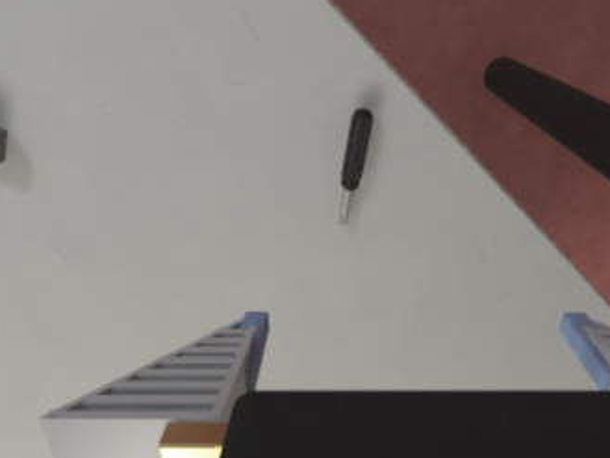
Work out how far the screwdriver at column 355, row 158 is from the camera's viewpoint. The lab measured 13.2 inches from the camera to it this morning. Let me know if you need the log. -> 13.2 inches
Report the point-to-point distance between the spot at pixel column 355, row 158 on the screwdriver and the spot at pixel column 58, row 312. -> 12.1 inches
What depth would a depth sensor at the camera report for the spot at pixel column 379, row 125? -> 13.3 inches
